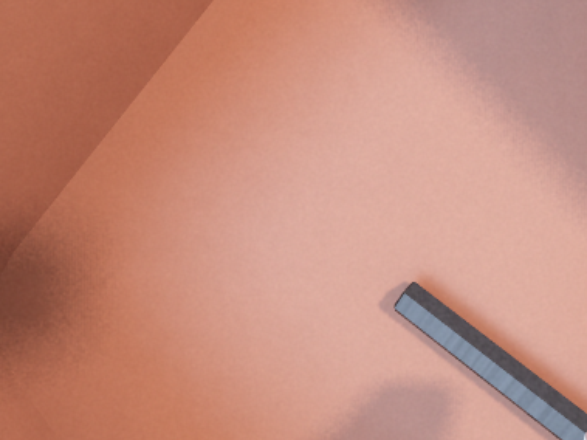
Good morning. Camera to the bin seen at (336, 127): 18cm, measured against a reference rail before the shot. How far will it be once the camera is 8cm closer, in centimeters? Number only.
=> 10
